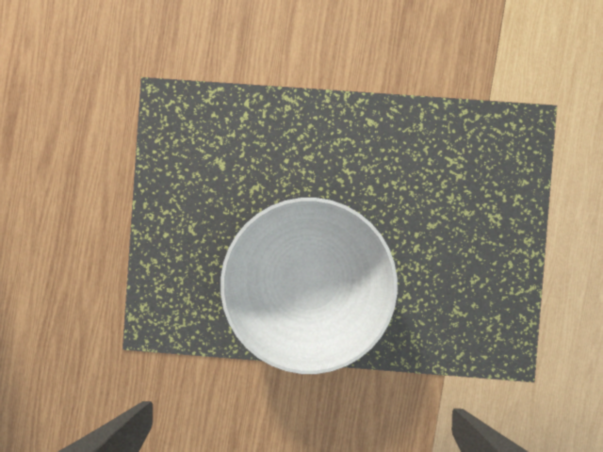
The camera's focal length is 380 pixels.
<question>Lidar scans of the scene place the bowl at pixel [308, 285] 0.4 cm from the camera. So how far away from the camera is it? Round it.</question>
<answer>That 0.4 cm doesn't fit this picture. I'd estimate 0.4 m.</answer>
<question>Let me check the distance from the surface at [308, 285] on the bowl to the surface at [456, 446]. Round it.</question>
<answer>0.96 m</answer>
